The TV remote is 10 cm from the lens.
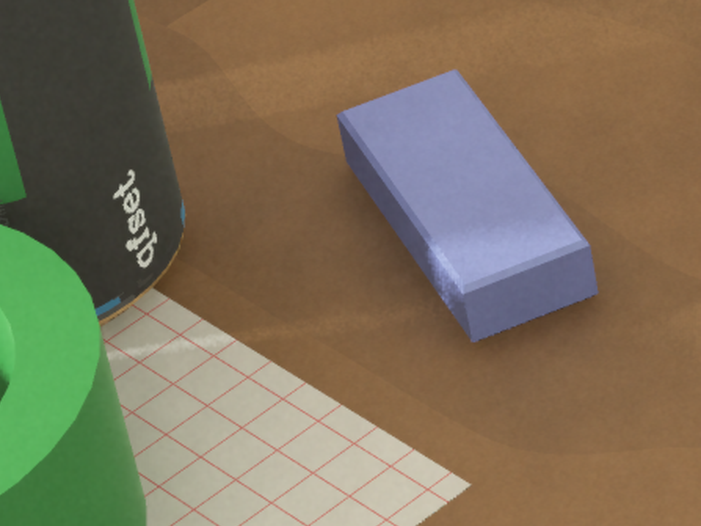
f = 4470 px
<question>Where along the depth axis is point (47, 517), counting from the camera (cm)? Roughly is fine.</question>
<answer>87</answer>
